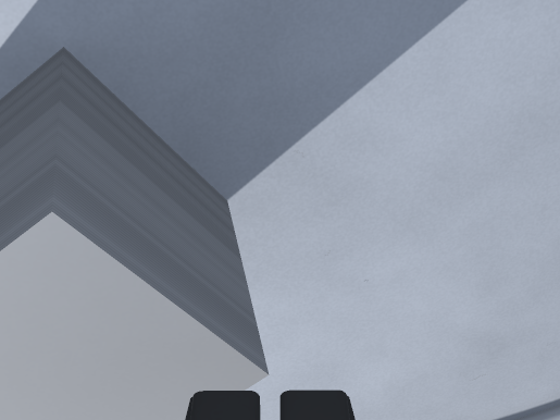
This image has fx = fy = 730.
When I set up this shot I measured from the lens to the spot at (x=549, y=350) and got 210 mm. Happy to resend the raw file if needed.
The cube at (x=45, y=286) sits 97 mm from the camera.
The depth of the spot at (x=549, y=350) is 210 mm.
